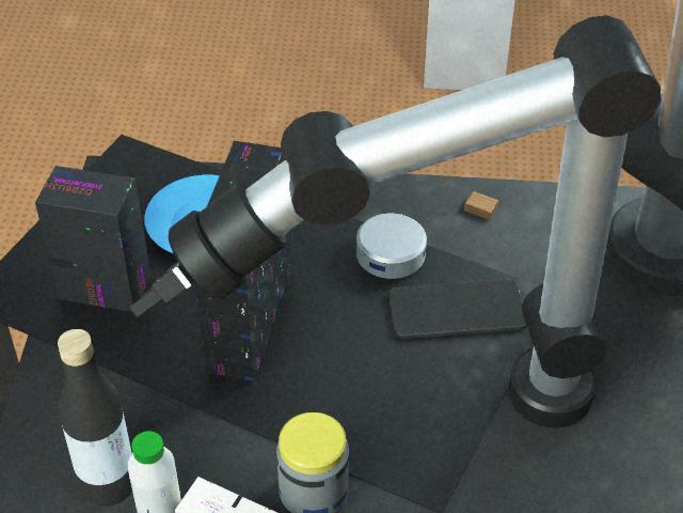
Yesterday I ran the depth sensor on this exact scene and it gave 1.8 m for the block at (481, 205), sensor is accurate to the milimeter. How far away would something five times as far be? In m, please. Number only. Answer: 9
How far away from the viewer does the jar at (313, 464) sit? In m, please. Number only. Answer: 1.38
